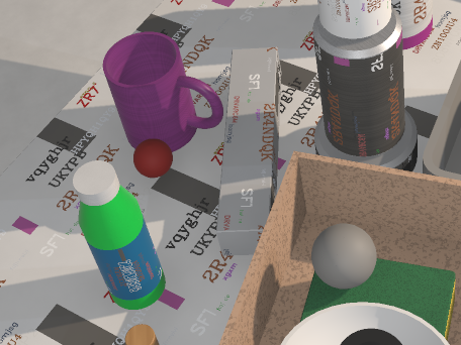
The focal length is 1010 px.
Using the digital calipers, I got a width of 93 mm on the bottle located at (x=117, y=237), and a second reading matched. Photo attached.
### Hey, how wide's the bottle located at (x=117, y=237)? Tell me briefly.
93 mm, as you mentioned.

